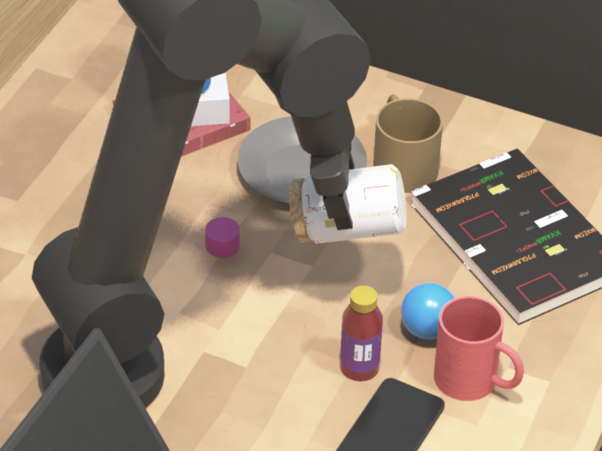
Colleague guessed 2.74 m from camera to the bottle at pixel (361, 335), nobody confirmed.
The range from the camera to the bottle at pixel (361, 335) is 2.35 m.
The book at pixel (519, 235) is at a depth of 2.55 m.
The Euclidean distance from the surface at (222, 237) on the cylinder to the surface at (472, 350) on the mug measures 0.37 m.
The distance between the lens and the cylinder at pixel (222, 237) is 2.53 m.
